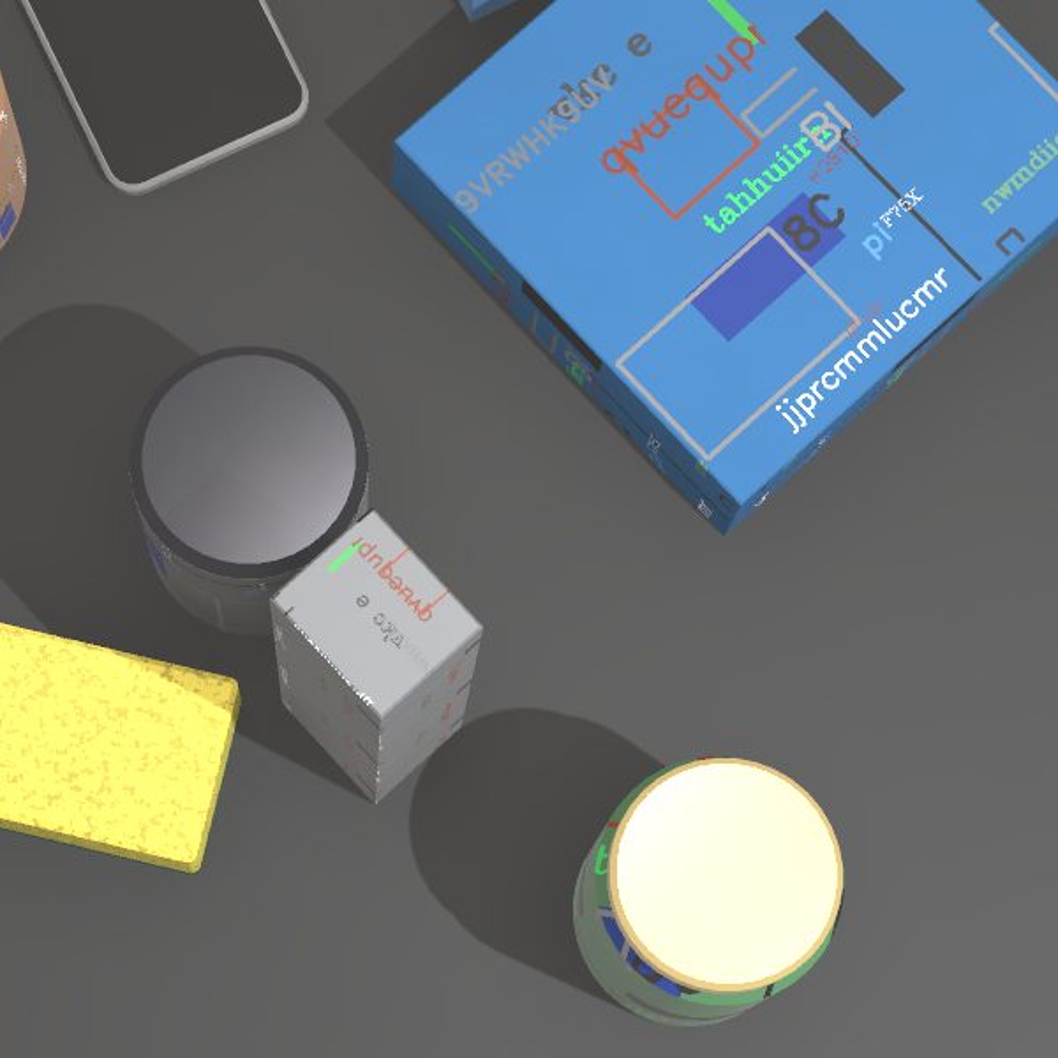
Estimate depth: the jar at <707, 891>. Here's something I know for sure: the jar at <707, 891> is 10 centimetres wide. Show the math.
Actual size ≈ 10.0 cm (from the question)
Endpoints: (644, 781), (767, 997)
Size in the image = √((767 − 644)² + (997 − 781)²) = 249 px
Focal length ≈ 3440 px
Depth = focal length × actual size / size in the image = 3440 × 10.0 / 249 = 138.2 cm
